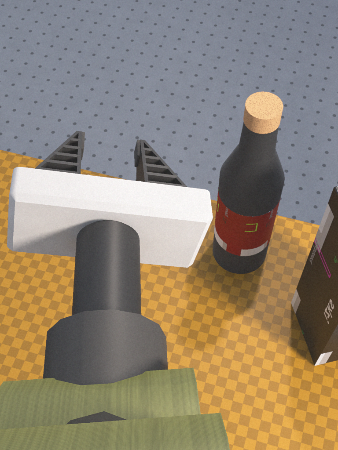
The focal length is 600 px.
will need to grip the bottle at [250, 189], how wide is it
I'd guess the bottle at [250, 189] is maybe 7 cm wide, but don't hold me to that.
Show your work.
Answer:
Distance from the camera ≈ 55.3 cm
Edges: (219, 175), (282, 190)
Size in pixels = √((282 − 219)² + (190 − 175)²) = 65 px
Real size = distance from the camera × size in pixels ÷ focal length = 55.3 × 65 ÷ 600 = 6.0 cm
